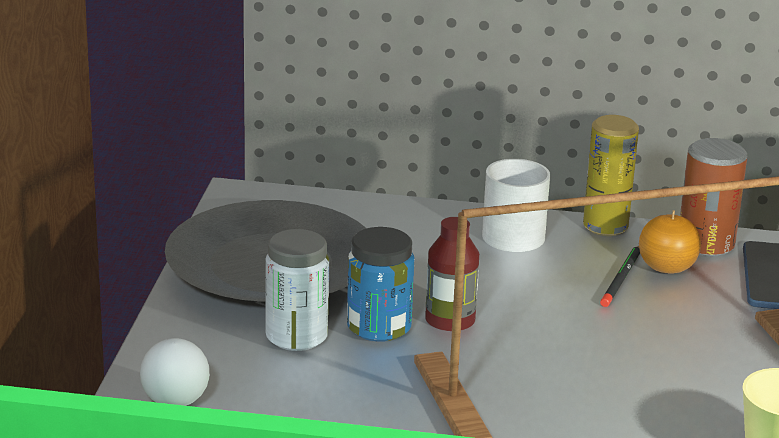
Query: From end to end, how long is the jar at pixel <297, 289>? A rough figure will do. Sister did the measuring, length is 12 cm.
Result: 12 cm
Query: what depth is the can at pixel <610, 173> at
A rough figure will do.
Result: approximately 198 cm
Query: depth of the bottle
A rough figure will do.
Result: approximately 180 cm
